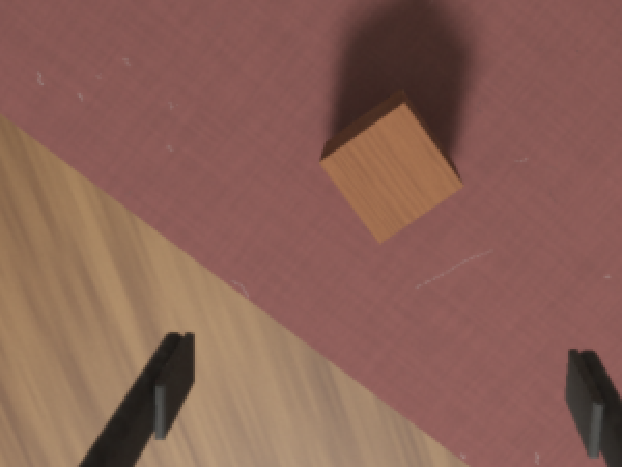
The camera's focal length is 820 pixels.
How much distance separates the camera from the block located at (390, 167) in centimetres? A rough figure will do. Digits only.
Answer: 25
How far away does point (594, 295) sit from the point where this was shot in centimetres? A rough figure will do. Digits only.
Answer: 29
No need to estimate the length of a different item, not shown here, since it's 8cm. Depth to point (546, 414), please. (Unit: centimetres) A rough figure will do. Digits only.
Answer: 31
